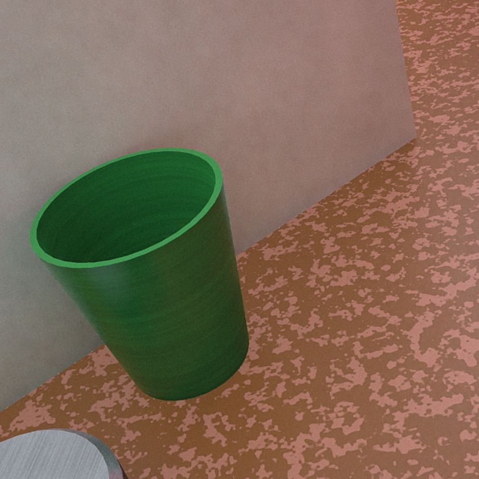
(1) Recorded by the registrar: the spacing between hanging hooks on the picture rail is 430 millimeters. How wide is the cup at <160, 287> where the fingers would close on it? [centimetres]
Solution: Looks like 7.5 centimetres.
